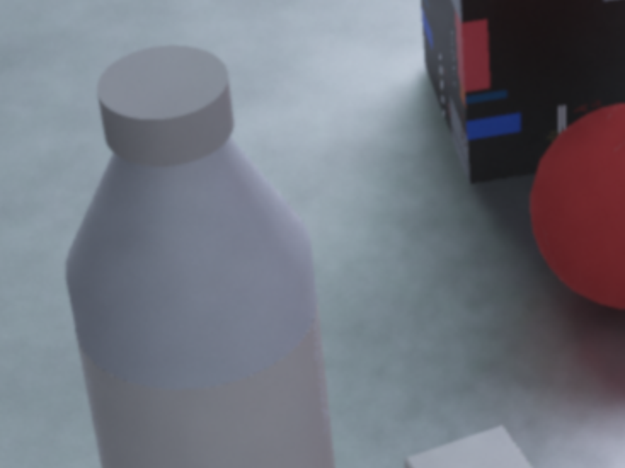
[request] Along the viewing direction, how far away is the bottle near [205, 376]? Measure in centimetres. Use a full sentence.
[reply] The bottle near [205, 376] is at a depth of 55.1cm.
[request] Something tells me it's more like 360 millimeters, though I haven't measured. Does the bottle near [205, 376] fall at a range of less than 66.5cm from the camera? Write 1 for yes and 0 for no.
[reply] 1
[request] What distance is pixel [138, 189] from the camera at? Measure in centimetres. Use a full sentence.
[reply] Pixel [138, 189] has a depth from the camera of 53.8cm.
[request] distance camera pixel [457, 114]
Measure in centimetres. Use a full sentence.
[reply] In camera coordinates, pixel [457, 114] has a depth of 77.4cm.
